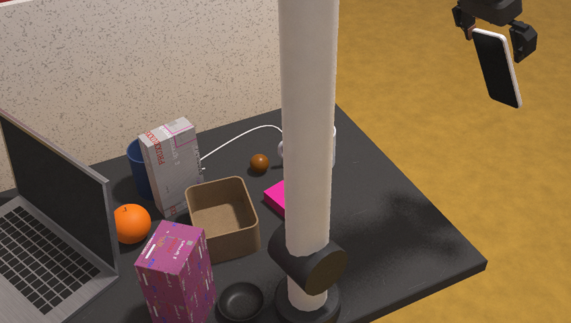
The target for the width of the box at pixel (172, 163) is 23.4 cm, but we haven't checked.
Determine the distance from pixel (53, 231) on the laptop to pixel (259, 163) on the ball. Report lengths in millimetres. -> 414
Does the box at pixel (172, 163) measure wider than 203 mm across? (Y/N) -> N
